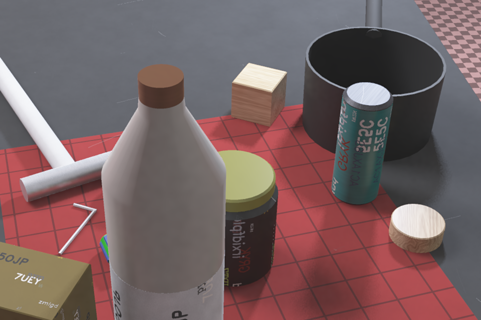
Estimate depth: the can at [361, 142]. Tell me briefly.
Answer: It's roughly 857 mm from the lens.
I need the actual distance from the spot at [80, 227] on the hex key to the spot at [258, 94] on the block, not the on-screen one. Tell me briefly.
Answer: Close to 286 mm.
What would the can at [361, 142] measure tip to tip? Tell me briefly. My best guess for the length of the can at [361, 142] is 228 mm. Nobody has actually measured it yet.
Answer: 139 mm, roughly.
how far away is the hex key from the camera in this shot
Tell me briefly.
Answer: Approximately 867 mm.
